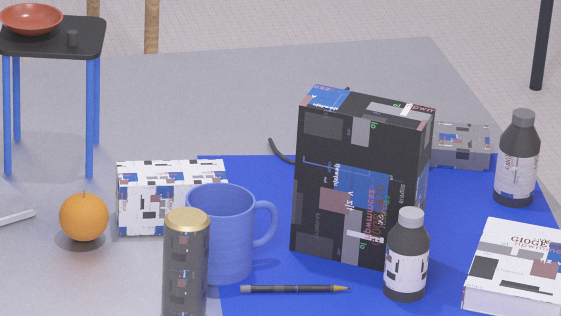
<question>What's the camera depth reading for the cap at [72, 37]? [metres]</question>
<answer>roughly 2.38 m</answer>
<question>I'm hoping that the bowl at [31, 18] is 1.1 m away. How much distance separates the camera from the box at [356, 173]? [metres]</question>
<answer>roughly 2.25 m</answer>
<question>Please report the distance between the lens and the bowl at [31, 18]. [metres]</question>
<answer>roughly 2.44 m</answer>
